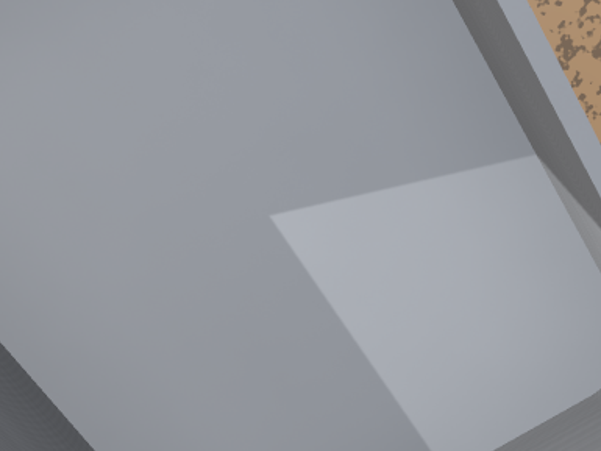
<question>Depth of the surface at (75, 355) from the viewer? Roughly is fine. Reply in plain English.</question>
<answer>0.32 meters.</answer>
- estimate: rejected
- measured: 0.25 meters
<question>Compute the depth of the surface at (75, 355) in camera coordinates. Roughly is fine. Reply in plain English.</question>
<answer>The answer is 0.25 meters.</answer>
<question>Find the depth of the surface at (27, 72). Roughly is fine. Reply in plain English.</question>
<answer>Depth: 0.23 meters.</answer>
